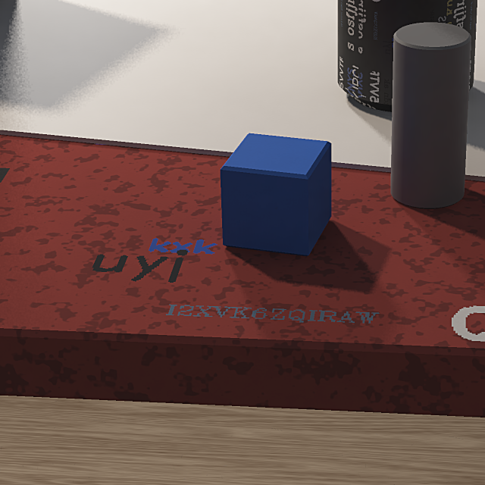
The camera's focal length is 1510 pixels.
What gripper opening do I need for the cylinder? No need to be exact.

3 centimetres

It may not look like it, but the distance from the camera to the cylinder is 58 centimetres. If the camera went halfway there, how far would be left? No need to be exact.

29 centimetres

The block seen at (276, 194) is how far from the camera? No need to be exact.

56 centimetres

